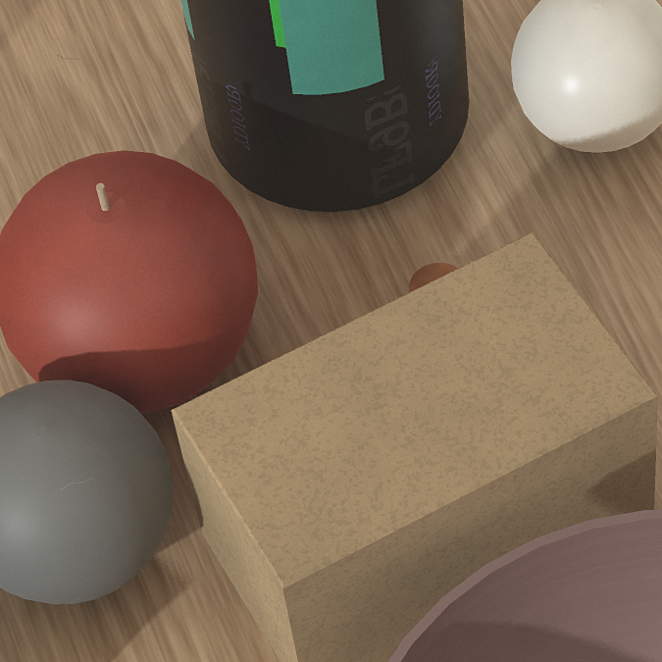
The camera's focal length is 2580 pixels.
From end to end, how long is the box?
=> 5.3 inches
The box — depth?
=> 28.3 inches
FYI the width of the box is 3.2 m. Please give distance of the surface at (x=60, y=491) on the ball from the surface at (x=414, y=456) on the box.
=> 4 inches
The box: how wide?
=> I think there's been a mix-up: it looks like 3.2 inches, not 3.2 m.
